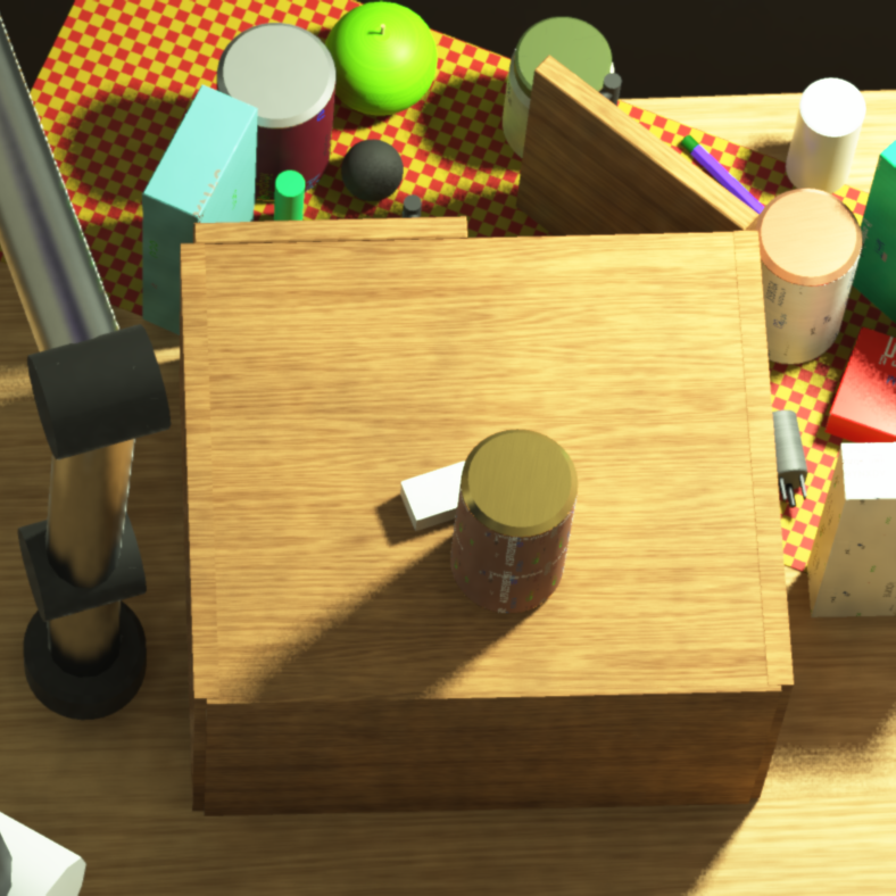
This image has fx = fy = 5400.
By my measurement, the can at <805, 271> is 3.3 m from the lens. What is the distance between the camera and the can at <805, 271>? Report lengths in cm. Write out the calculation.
Depth = 330.0 cm, as given
So the depth is 330.0 cm.
